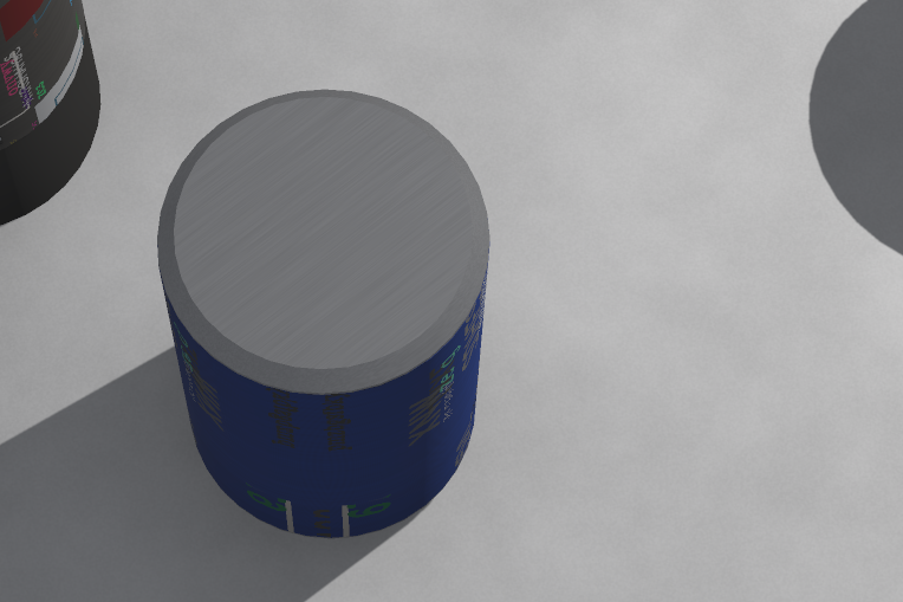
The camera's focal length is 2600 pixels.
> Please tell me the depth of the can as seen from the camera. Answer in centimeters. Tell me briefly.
Its depth is about 56.7 centimetres.
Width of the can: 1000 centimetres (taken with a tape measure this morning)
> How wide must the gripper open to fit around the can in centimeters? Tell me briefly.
I think there's been a mix-up: it looks like 7.2 centimetres, not 1000 centimetres.
